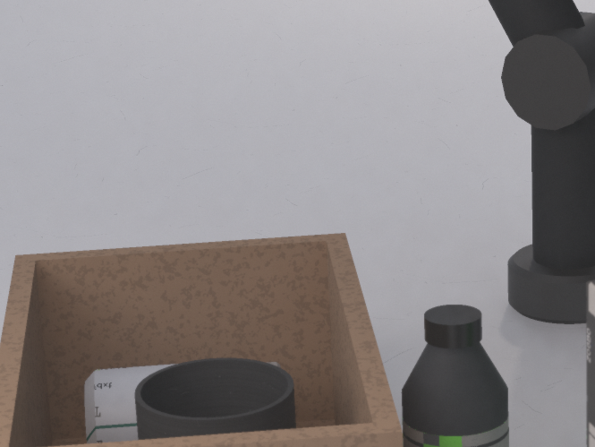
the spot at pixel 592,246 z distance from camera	1.456 m
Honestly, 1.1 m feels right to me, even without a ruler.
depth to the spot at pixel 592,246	1.456 m
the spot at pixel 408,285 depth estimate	1.544 m
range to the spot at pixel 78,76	2.182 m
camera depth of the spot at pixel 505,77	1.425 m
